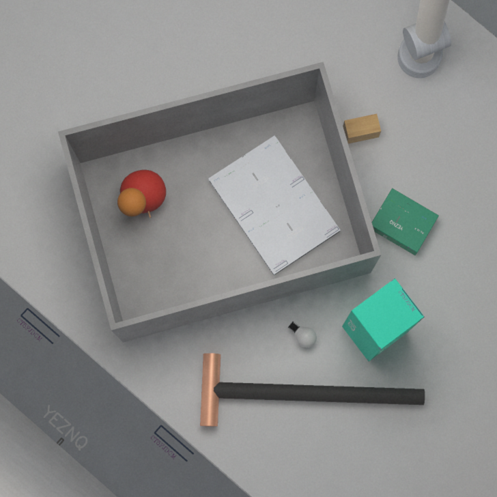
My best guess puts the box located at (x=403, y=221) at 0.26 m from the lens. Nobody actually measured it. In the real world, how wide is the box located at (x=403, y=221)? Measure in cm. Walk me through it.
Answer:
Distance from the camera ≈ 198.7 cm
Edge pixels: (380, 208), (427, 235)
Size in the image = √((427 - 380)² + (235 - 208)²) = 54 px
Focal length ≈ 1270 px
True size = distance from the camera · size in the image / focal length = 198.7 · 54 / 1270 = 8.4 cm
